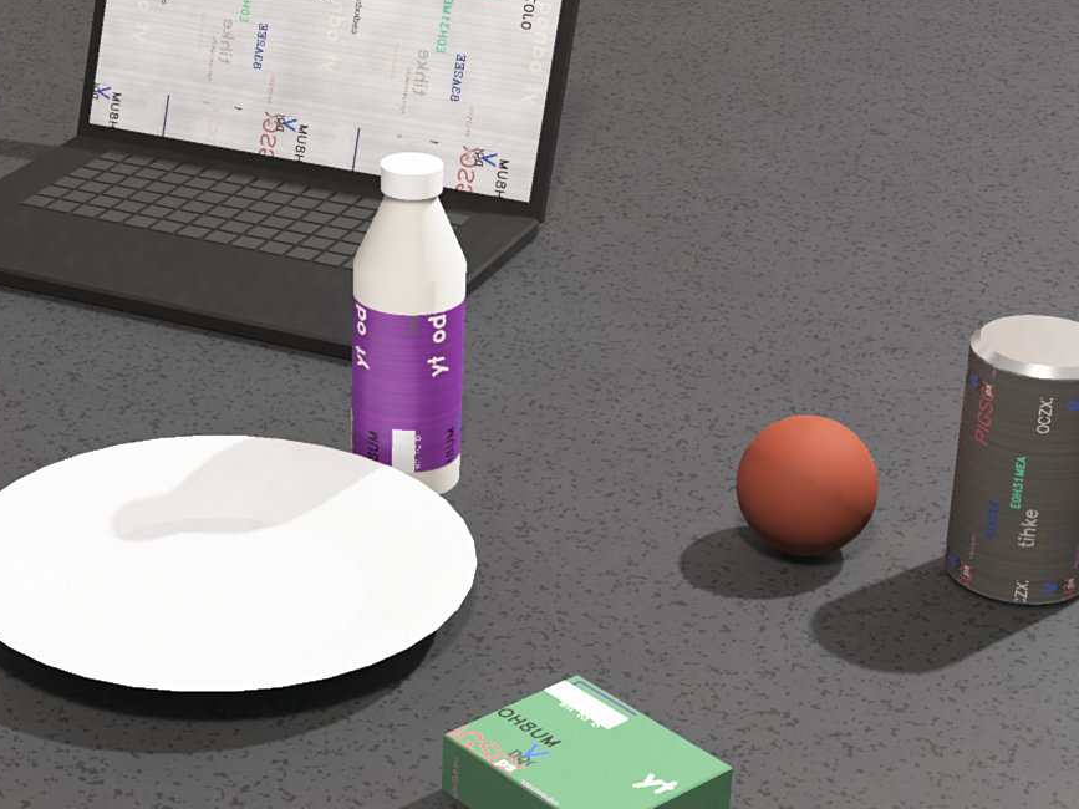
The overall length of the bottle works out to 0.16m.
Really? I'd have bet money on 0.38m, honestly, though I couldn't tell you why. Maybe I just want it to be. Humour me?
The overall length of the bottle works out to 0.16m.
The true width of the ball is 0.06m.
